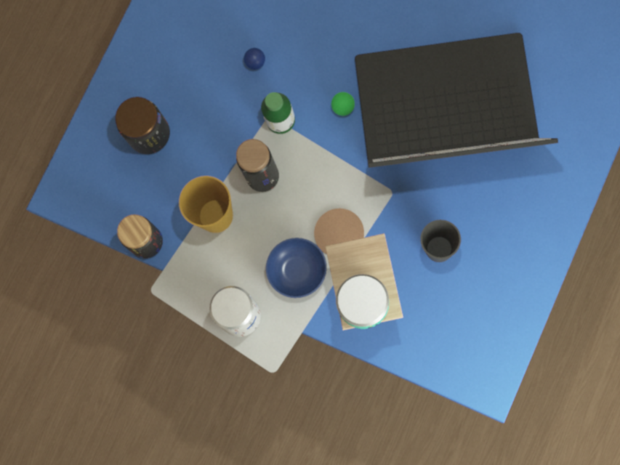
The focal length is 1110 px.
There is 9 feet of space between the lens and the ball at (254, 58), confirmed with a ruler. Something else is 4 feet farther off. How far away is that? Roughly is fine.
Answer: 13 feet
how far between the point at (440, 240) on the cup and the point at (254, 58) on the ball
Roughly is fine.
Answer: 2 feet
